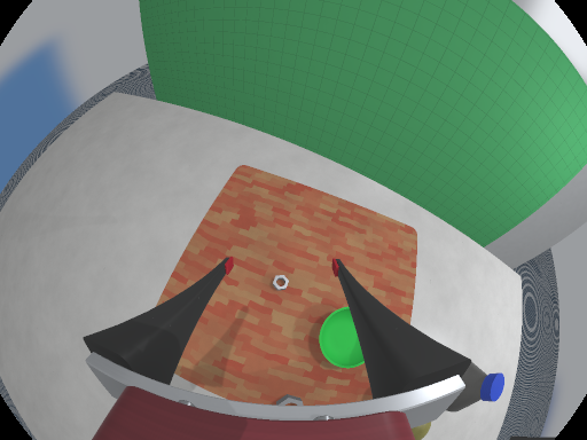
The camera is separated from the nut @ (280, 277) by 0.28 metres.
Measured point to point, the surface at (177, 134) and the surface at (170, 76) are 0.51 metres apart.
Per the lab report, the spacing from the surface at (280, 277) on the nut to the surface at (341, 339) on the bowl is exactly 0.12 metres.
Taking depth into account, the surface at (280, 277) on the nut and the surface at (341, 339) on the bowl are 0.12 metres apart.
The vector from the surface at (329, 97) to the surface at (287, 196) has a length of 0.34 metres.
